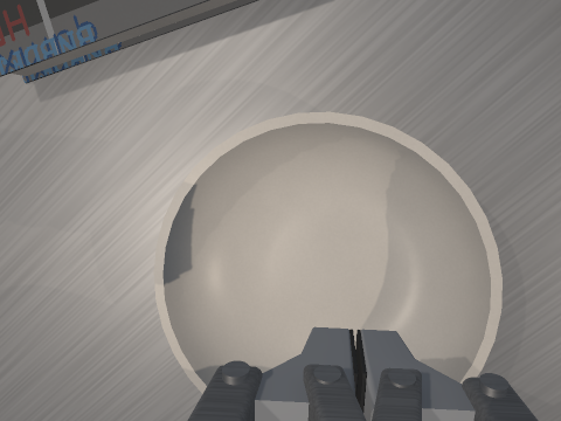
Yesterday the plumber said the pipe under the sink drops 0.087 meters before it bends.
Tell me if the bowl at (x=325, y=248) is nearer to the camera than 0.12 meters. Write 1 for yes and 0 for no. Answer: 0
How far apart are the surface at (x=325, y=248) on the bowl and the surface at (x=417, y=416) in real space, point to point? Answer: About 0.09 meters.
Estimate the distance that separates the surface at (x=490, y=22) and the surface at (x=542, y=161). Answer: Around 0.045 meters.
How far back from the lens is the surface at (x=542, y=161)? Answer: It's 0.14 meters away.
